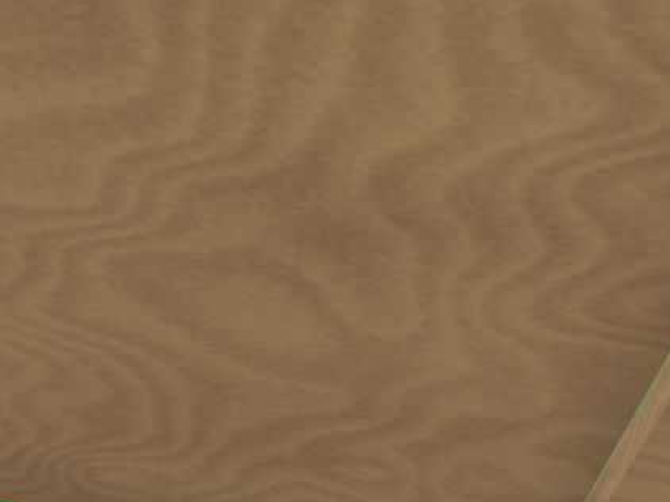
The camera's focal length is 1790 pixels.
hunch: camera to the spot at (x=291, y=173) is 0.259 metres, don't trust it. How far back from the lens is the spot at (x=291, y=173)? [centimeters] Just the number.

30.8

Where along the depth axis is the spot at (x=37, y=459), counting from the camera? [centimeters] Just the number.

45.8

